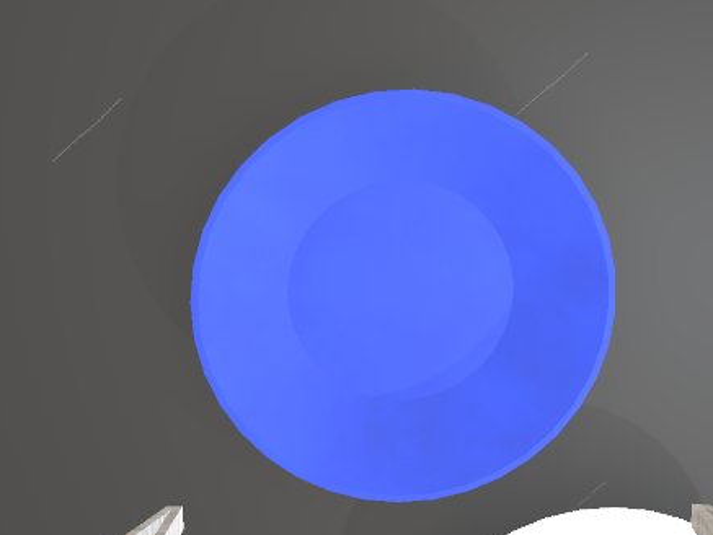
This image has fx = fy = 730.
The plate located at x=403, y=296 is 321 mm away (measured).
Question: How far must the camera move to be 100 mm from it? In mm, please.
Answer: 221

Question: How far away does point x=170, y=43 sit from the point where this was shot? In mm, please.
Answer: 297

